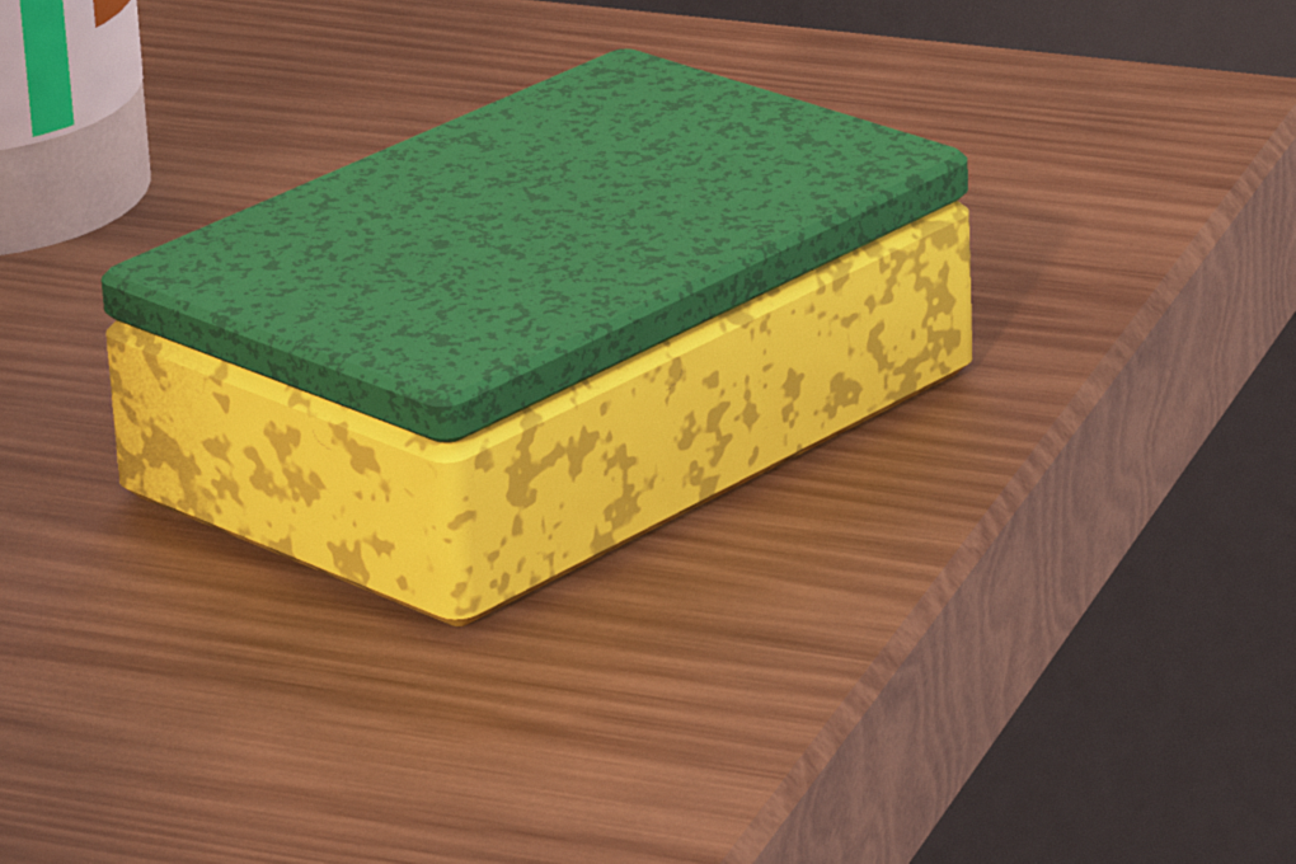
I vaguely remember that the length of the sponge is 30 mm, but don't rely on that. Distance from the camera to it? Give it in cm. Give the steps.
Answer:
Actual span: about 10.7 cm
Opposite edges: (156, 502), (963, 155)
Span in pixels = sqrt((963 - 156)^2 + (502 - 155)^2) = 878 px
Focal length: about 5700 px
Distance from the camera = focal length * actual span / span in pixels = 5700 * 10.7 / 878 = 69.5 cm
